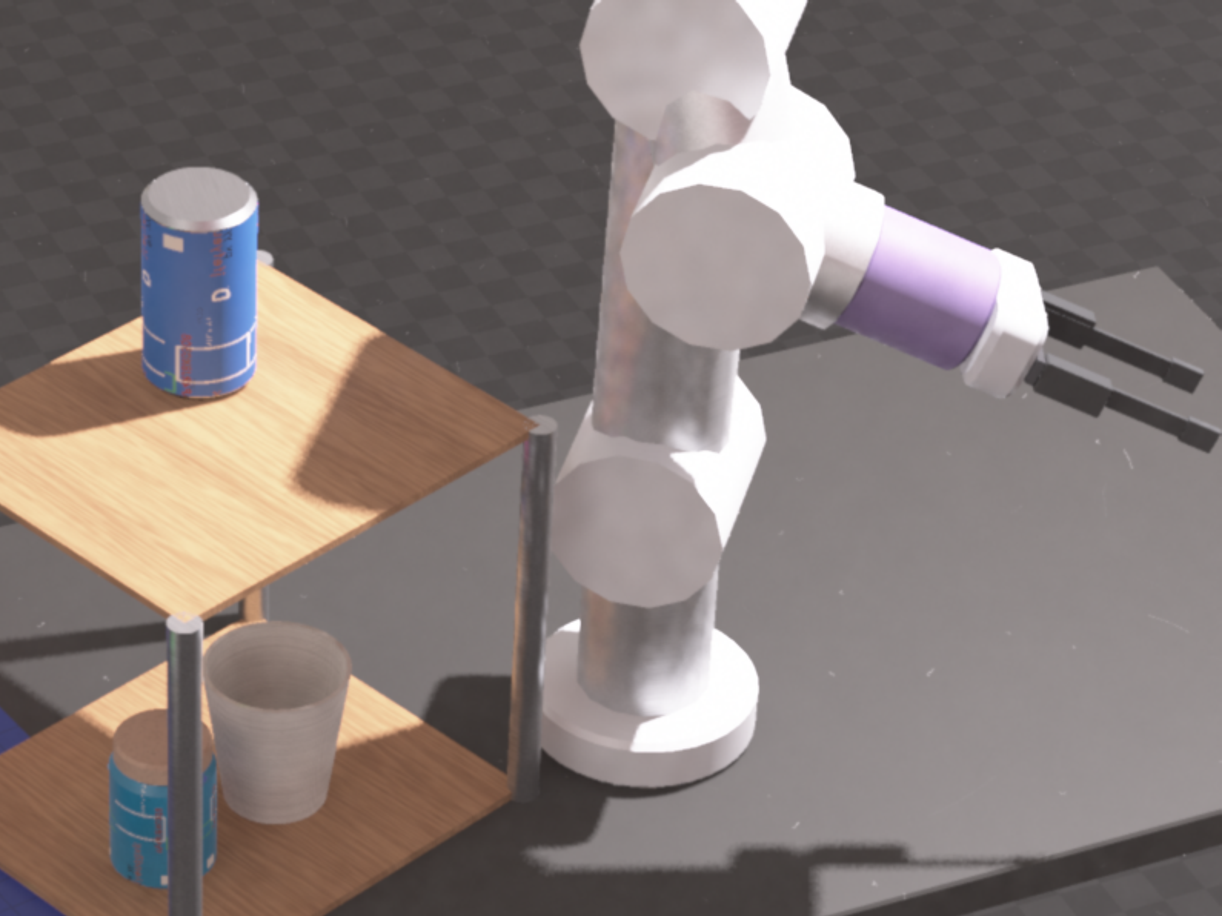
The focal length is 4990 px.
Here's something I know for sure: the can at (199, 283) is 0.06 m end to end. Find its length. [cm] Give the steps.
Actual size = 6.0 cm (from the question)
Answer: 6.0 cm
